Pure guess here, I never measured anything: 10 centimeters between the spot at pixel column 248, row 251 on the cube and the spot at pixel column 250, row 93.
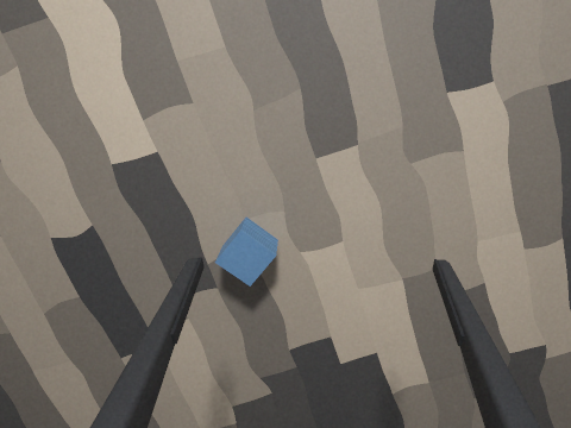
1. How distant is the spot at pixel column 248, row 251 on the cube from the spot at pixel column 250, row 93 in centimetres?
Roughly 7.4 centimeters
